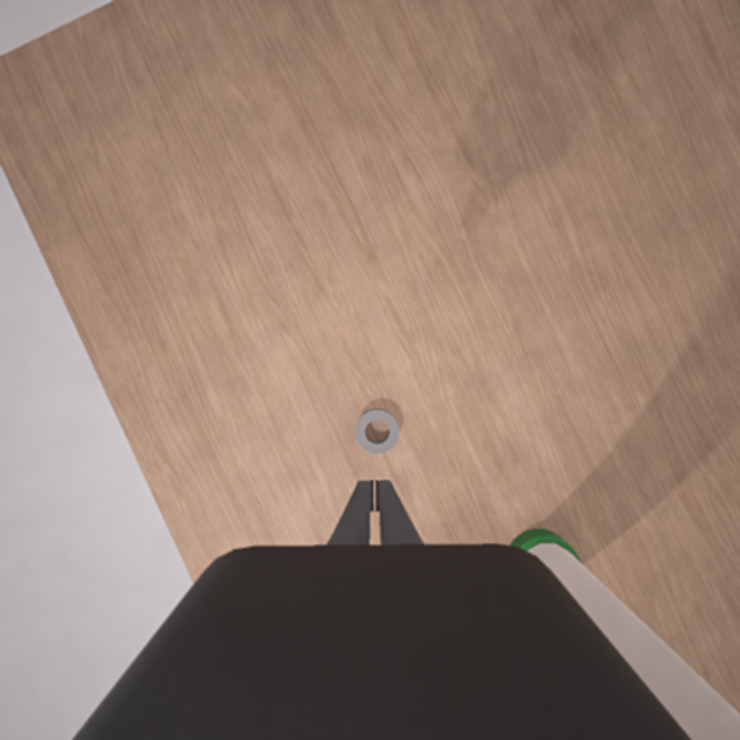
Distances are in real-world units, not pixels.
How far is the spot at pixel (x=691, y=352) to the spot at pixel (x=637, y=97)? 34.8 cm
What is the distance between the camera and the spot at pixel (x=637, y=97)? 37.1 cm
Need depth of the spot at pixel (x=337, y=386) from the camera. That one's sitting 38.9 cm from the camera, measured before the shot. 38.9 cm
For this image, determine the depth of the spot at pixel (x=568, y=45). 38.2 cm
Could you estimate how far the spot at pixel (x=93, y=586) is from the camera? 116.9 cm
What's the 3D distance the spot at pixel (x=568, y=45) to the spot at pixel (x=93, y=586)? 212.5 cm
